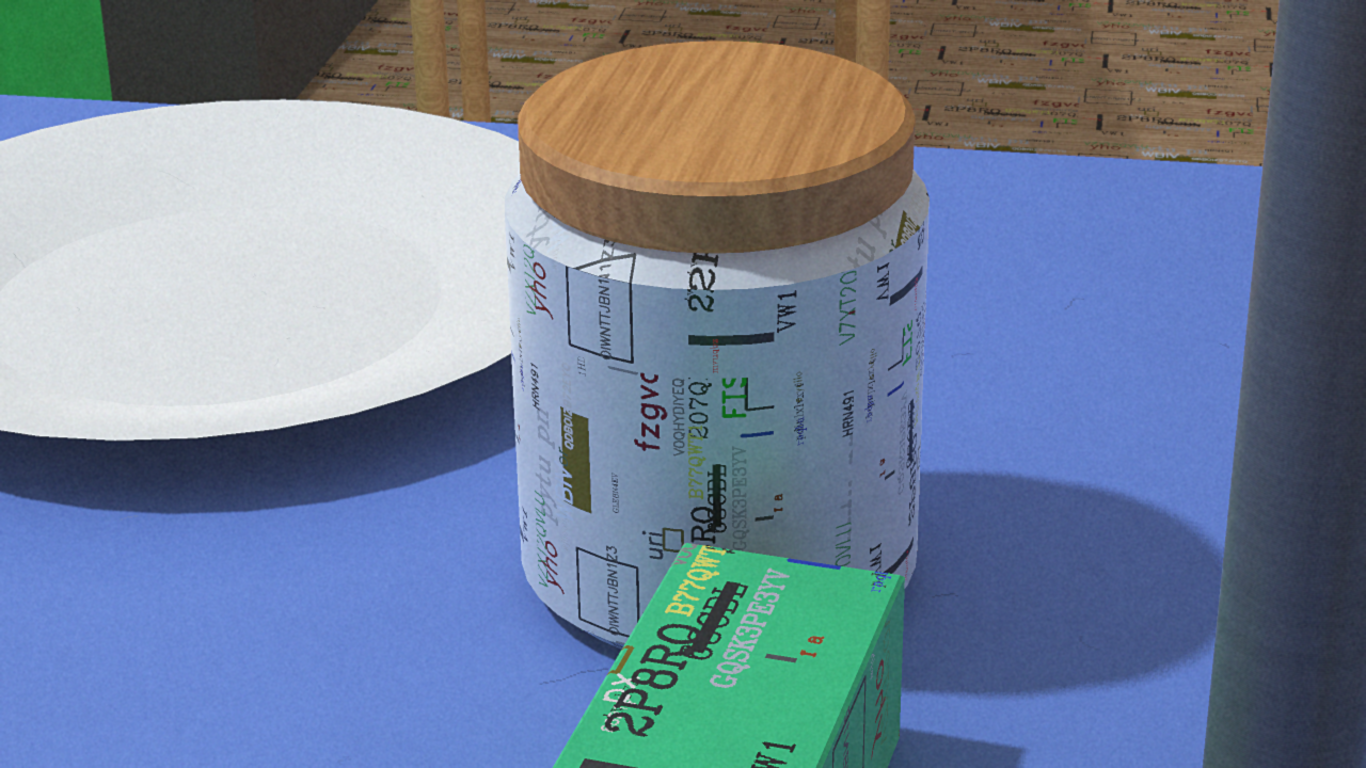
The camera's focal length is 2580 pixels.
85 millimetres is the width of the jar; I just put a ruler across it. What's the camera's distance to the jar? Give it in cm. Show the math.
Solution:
True size ≈ 8.5 cm, as given
Edges: (511, 352), (924, 332)
Apparent size = sqrt((924 - 511)^2 + (352 - 332)^2) = 413 px
Distance = focal length * true size / apparent size = 2580 * 8.5 / 413 = 53.1 cm
